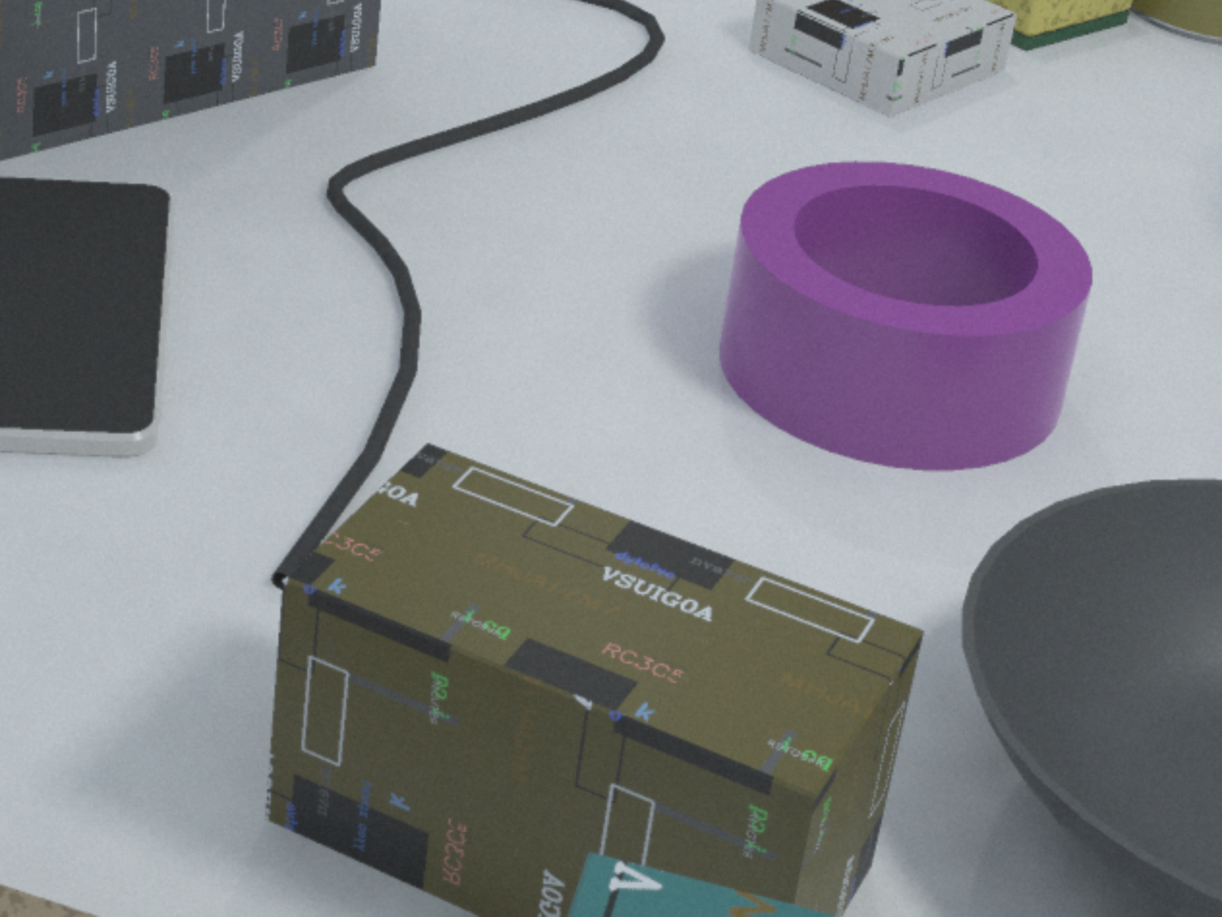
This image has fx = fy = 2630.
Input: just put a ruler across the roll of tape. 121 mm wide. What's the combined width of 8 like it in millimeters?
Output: 968 mm.
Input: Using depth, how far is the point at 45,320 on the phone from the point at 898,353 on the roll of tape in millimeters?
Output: 296 mm.
